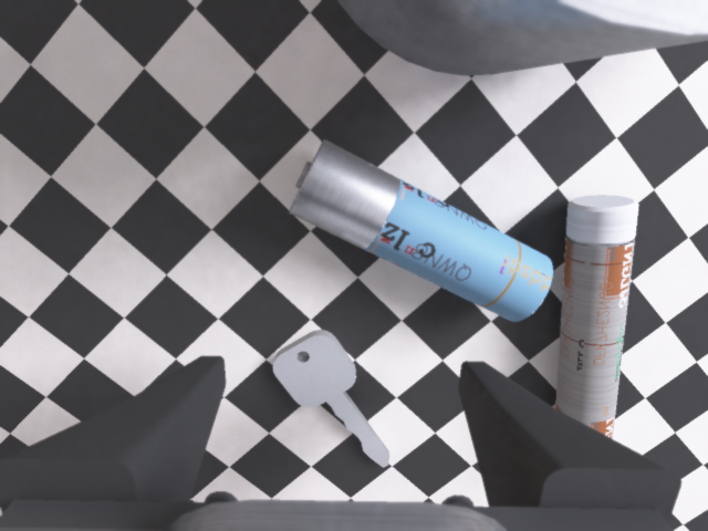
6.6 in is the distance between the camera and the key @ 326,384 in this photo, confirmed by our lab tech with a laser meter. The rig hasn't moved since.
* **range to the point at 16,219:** 5.9 in
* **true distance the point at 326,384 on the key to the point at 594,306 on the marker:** 3.6 in
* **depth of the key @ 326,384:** 6.6 in
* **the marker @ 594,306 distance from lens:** 5.7 in
